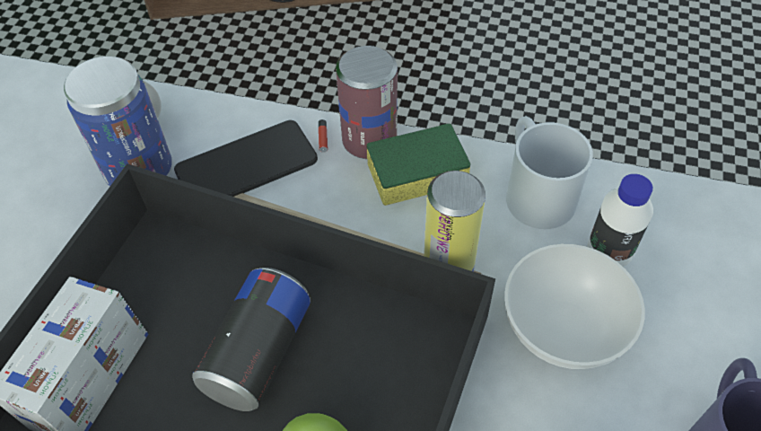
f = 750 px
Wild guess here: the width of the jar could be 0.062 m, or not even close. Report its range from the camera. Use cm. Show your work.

True span ≈ 7.6 cm
Edges: (82, 134), (152, 108)
Span in pixels = sqrt((152 - 82)^2 + (134 - 108)^2) = 75 px
Distance from the camera = focal length * true span / span in pixels = 750 * 7.6 / 75 = 76.0 cm
